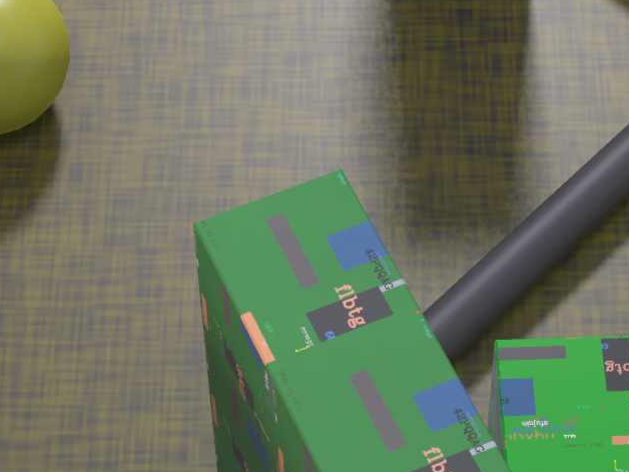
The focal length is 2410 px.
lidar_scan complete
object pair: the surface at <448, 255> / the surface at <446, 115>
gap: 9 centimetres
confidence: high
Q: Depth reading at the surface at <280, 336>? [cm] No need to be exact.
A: 85
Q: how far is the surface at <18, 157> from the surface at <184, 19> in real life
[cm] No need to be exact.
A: 13
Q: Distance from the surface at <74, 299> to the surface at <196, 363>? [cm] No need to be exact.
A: 7
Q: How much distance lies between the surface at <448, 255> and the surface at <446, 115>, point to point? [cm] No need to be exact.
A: 9
